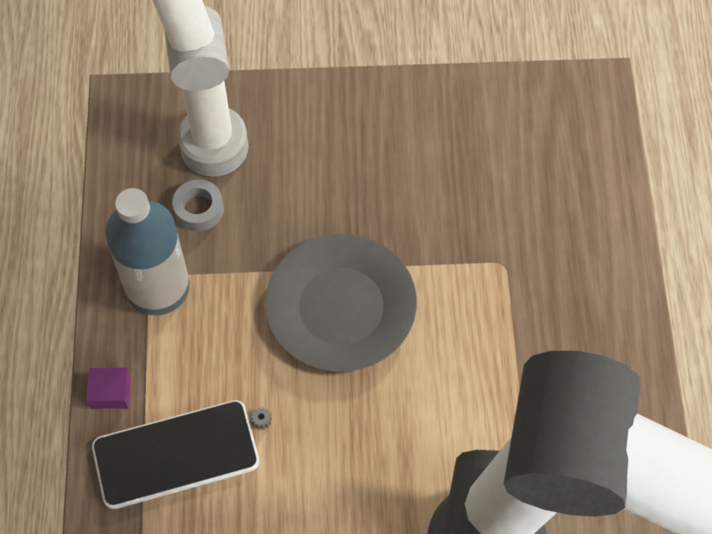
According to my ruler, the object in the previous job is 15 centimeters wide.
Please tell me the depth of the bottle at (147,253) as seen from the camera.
about 129.6 centimeters
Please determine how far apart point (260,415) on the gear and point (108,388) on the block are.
about 15.2 centimeters
